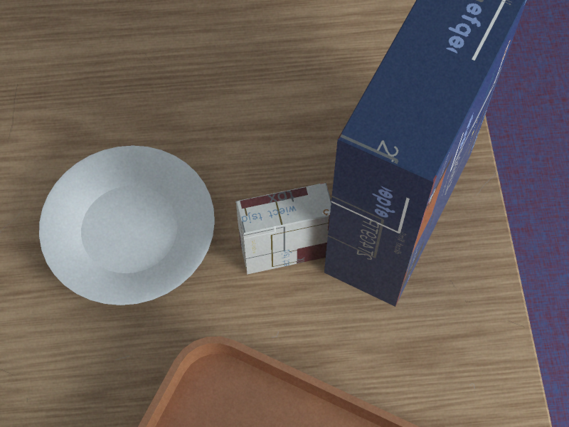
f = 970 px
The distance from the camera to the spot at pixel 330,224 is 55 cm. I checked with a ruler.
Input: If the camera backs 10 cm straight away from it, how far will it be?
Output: 65 cm.
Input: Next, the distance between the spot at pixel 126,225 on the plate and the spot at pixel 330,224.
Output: 15.1 cm.
